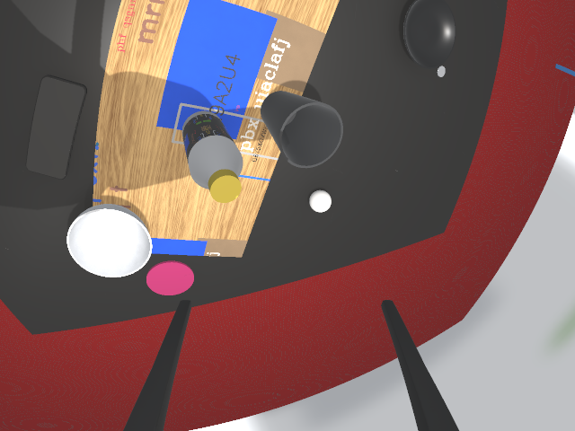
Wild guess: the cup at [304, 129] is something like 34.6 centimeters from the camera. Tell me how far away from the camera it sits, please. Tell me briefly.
Its depth is about 40.6 centimeters.
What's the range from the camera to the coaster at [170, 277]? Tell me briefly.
It's roughly 52.1 centimeters from the lens.
